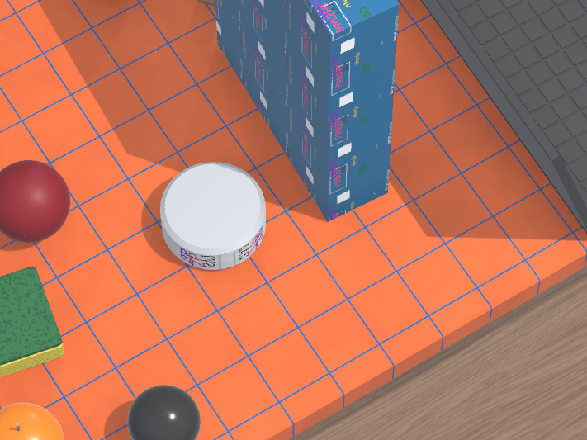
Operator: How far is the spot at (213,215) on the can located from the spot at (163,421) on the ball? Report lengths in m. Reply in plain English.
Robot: Estimated: 0.19 m.
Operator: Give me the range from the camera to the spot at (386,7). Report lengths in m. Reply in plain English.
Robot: Around 1.94 m.
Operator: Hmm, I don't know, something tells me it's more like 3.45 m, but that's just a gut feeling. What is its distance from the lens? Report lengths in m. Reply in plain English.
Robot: Looks like 1.94 m.
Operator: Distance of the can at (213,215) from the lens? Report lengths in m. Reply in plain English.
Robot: Approximately 2.15 m.
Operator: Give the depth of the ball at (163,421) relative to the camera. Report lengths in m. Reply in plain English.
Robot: Somewhere near 2.05 m.
